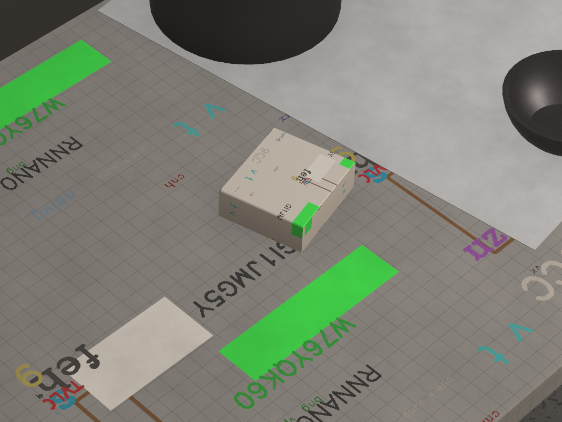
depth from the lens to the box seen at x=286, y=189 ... 1.45 m
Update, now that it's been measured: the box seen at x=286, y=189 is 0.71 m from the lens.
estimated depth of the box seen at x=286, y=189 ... 0.71 m
